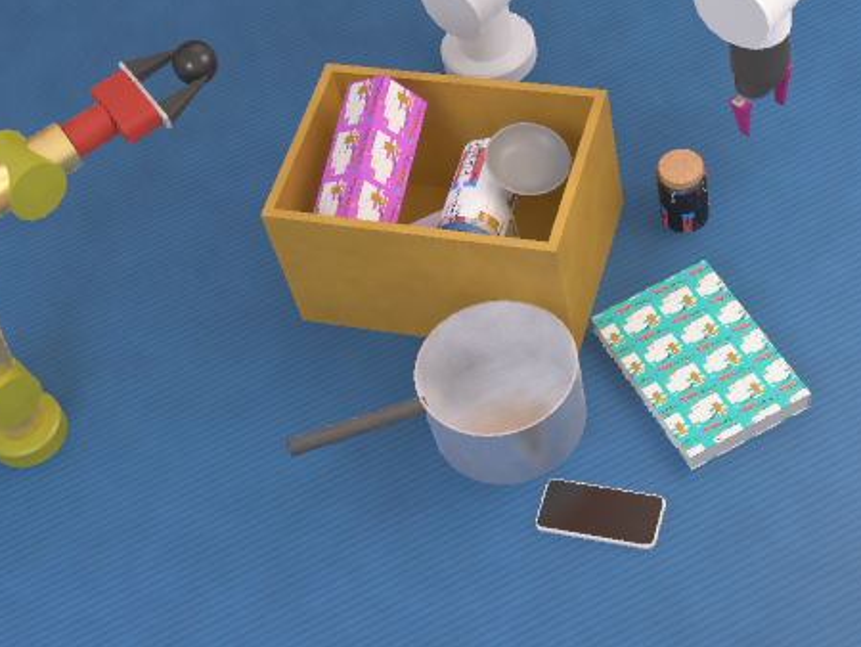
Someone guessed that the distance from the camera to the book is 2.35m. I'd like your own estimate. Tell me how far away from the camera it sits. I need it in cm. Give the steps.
Physical size ≈ 17.3 cm
Endpoints: (645, 402), (754, 324)
Size in the image = √((754 - 645)² + (402 - 324)²) = 134 px
Focal length ≈ 1800 px
Distance from the camera = focal length · physical size / size in the image = 1800 · 17.3 / 134 = 232.4 cm
